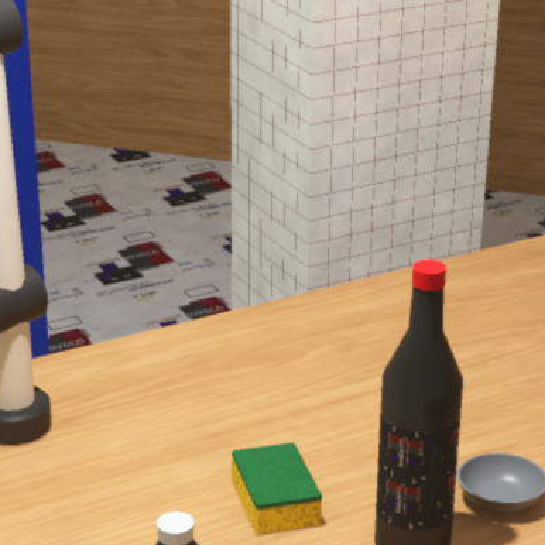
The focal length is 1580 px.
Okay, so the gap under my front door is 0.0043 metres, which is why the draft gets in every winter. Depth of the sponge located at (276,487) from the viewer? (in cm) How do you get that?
Real size: about 7.9 cm
Opposite edges: (238, 493), (313, 482)
Size in the image = sqrt((313 - 238)^2 + (493 - 482)^2) = 76 px
Distance = focal length * real size / size in the image = 1580 * 7.9 / 76 = 164.2 cm
